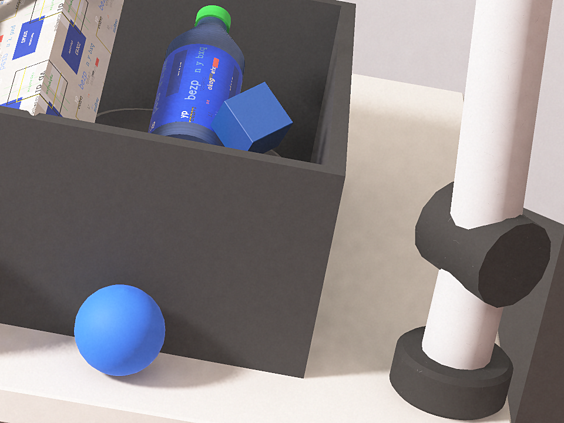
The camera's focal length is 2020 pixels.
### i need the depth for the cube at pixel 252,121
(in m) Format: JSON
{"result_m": 1.6}

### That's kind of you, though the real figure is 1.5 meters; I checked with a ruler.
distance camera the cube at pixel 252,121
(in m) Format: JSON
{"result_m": 1.5}

